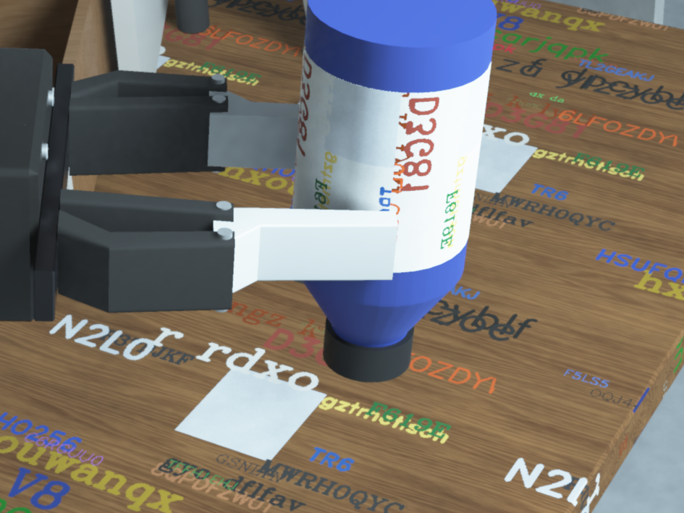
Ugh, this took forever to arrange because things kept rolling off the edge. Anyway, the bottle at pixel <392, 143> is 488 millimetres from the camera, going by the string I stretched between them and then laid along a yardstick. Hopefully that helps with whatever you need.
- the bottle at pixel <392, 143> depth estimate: 488 millimetres
